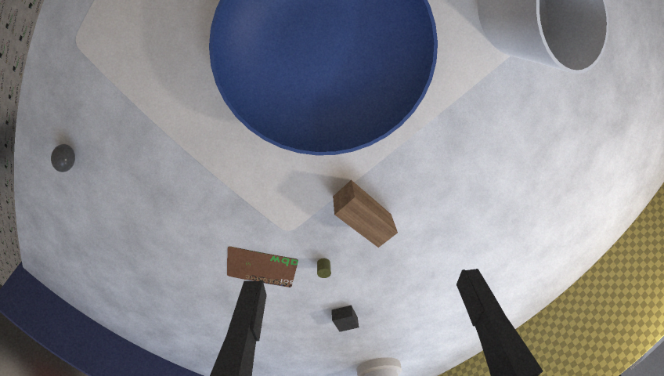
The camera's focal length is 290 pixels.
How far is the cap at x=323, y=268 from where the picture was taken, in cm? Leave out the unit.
32.4
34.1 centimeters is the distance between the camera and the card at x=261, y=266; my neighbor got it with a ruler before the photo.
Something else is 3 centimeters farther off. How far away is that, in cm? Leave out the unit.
37.1
